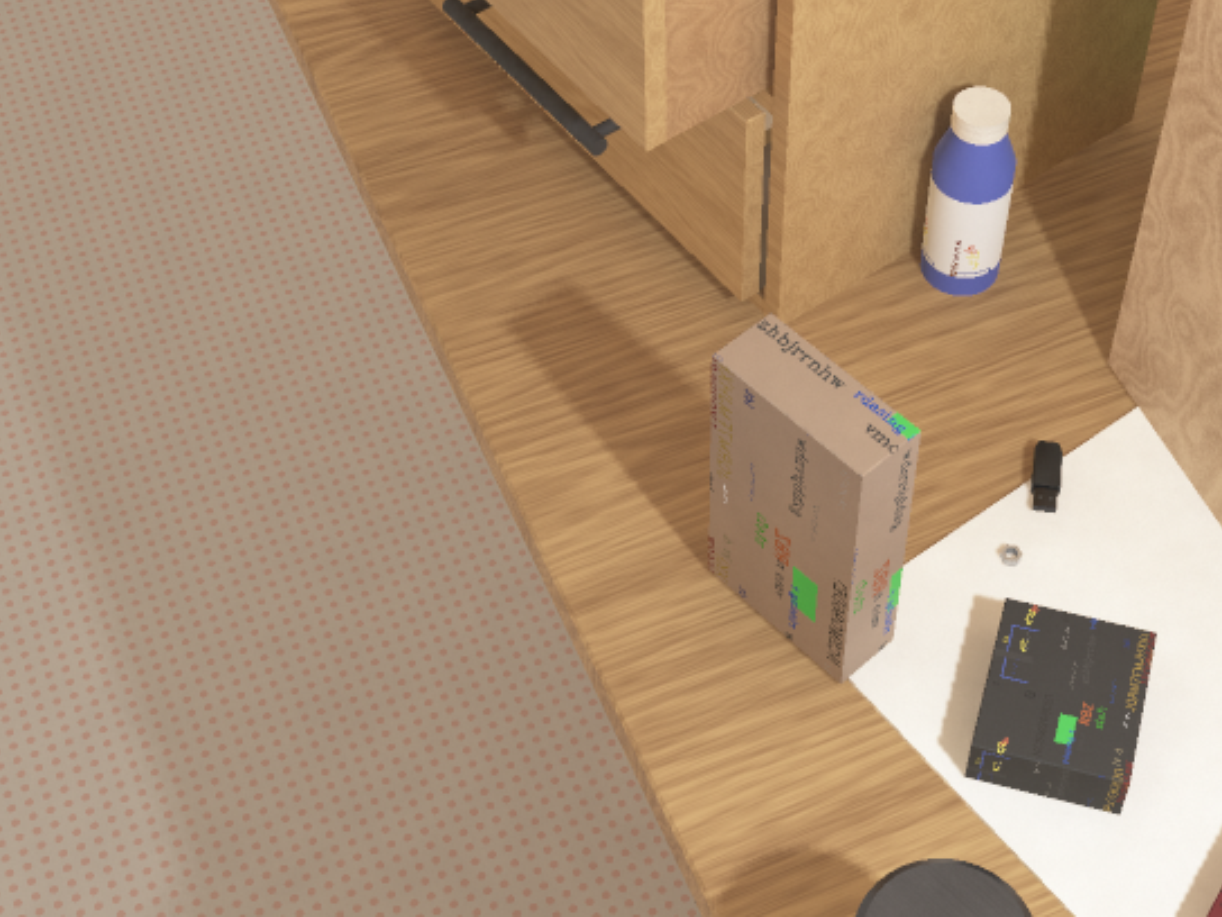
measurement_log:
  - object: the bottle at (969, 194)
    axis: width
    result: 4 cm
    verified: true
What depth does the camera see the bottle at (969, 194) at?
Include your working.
True span ≈ 4.0 cm (given)
Opposite edges: (931, 185), (1009, 197)
Span in pixels = √((1009 − 931)² + (197 − 185)²) = 79 px
Focal length ≈ 2190 px
Distance from the camera = focal length × true span / span in pixels = 2190 × 4.0 / 79 = 110.9 cm
